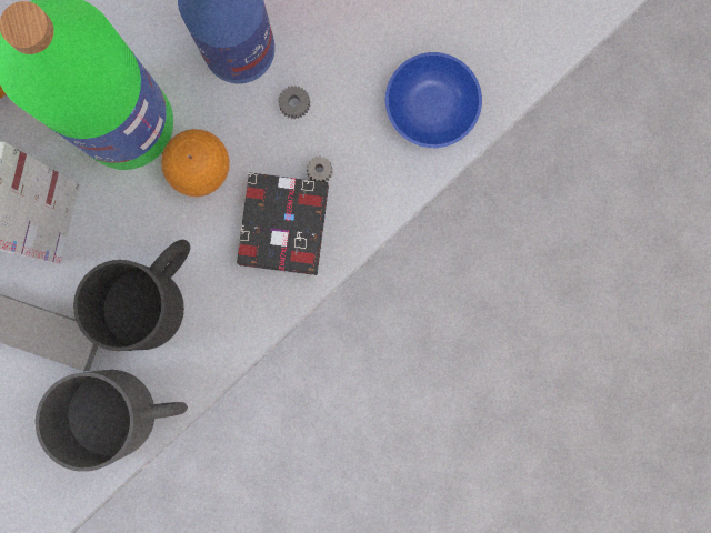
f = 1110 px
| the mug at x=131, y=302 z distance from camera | 0.992 metres |
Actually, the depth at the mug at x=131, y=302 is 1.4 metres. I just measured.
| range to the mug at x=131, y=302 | 1.4 metres |
